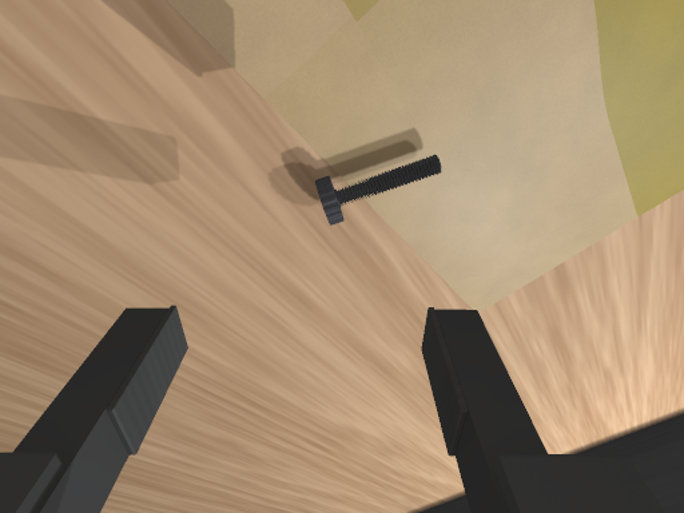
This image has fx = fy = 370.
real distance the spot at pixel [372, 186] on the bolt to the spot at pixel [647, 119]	4.9 inches.
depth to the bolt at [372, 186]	5.7 inches.
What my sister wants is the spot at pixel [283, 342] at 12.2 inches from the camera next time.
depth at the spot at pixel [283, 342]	8.5 inches.
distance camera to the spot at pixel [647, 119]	6.3 inches.
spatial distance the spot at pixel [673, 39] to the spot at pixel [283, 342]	8.7 inches.
